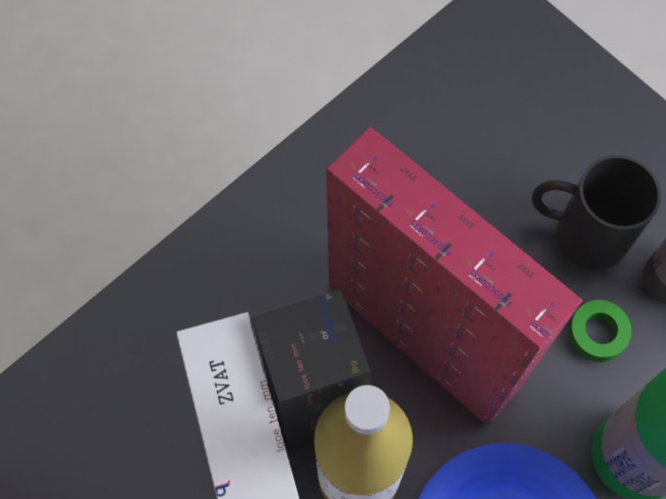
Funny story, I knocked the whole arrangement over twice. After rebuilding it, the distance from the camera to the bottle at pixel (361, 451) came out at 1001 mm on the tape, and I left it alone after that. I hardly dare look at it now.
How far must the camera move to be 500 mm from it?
501 mm.
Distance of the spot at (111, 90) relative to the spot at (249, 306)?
Approx. 1522 mm.
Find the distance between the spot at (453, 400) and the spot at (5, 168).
Approx. 1700 mm.
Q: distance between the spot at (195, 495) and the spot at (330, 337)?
Approx. 348 mm.
